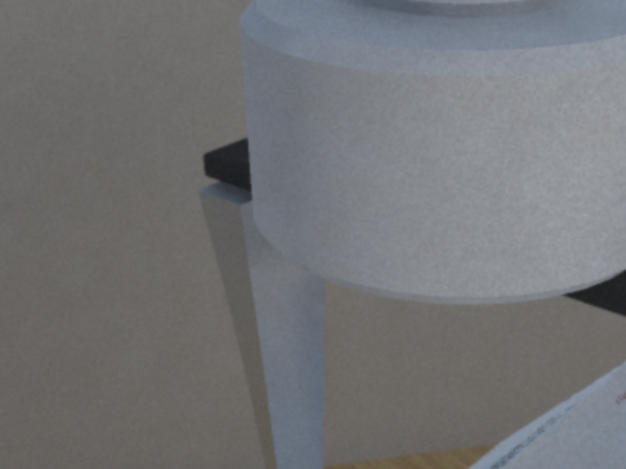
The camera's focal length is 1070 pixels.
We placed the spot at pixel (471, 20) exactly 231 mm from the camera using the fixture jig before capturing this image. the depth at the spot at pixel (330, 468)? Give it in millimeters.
The camera is 3735 mm from the spot at pixel (330, 468).

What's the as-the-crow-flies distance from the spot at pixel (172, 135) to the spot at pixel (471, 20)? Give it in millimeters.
3197 mm

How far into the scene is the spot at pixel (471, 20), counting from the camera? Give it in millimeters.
231 mm.

